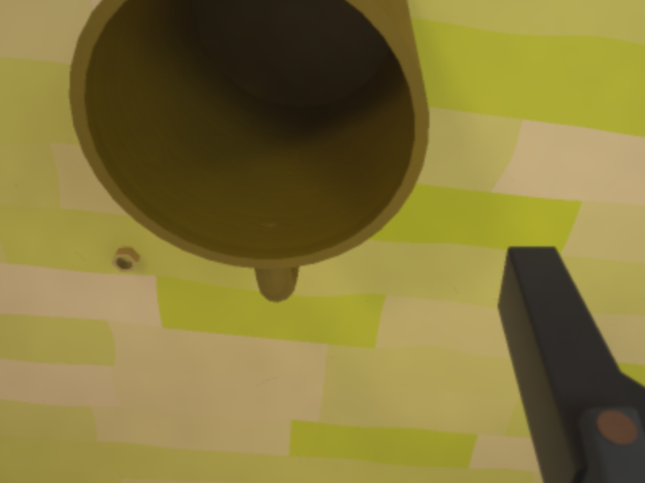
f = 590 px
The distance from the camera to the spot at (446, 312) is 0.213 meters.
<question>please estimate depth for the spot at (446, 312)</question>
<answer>0.213 meters</answer>
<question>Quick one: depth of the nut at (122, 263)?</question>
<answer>Roughly 0.206 meters</answer>
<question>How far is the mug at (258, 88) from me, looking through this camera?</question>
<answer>Roughly 0.162 meters</answer>
